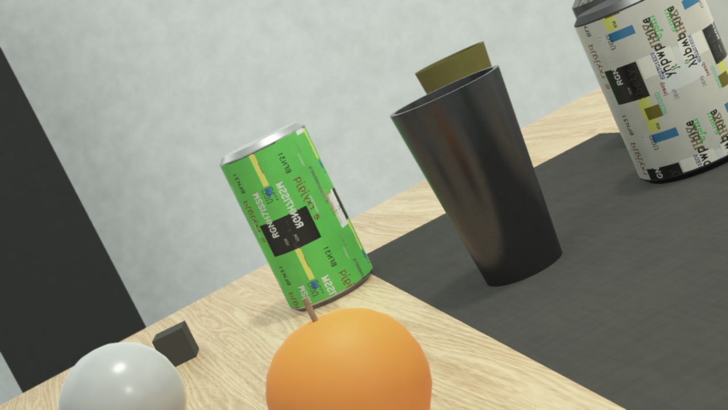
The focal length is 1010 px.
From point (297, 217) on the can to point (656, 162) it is 0.24 m.
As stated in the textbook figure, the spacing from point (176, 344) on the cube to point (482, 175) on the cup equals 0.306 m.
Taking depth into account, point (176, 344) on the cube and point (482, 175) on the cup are 0.306 m apart.
